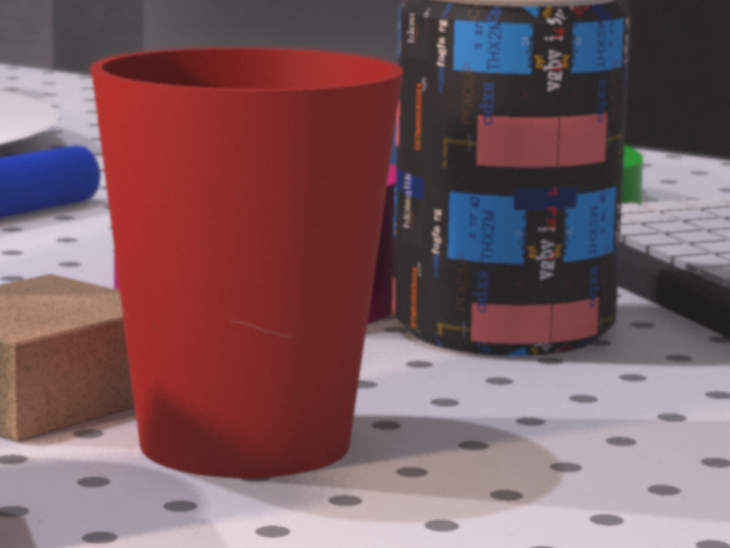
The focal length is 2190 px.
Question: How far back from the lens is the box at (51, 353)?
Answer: About 25 inches.

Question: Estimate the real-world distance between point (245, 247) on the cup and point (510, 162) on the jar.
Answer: Around 6 inches.

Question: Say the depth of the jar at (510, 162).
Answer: That's 28 inches.

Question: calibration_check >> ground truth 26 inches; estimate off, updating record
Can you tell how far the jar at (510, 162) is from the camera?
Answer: Depth: 26 inches.

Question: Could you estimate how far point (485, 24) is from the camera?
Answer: The camera is 26 inches from point (485, 24).

